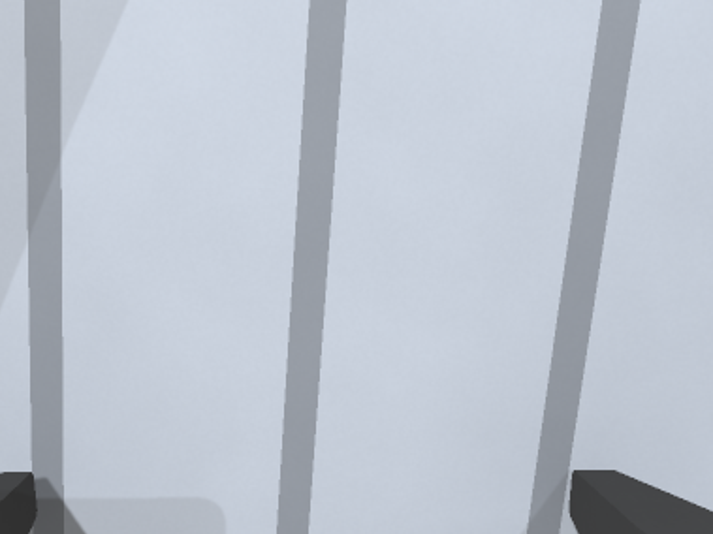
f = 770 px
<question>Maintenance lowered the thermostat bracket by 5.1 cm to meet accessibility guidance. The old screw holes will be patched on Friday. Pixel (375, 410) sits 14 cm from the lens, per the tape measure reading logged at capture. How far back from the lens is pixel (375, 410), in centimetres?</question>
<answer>14 cm</answer>
